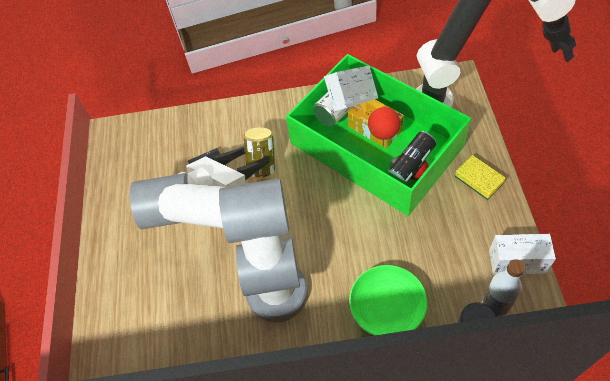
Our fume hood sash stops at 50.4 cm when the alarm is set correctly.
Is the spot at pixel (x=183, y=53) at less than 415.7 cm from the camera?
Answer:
yes
